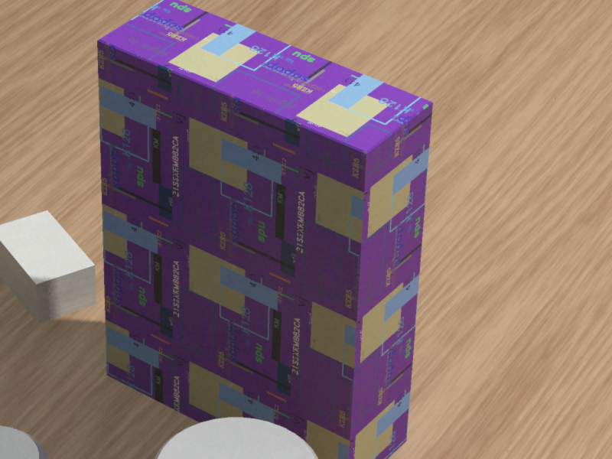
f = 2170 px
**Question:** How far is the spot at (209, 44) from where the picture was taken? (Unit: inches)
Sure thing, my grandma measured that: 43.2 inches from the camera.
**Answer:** I'll go with the given 43.2 inches.

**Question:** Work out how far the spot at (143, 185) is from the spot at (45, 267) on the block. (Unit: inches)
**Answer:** I get 6 inches.

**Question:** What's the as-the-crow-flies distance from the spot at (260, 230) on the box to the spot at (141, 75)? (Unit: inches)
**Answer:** I get 3.9 inches.

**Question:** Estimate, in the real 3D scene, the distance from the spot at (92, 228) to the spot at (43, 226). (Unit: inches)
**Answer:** It comes to 2.2 inches.

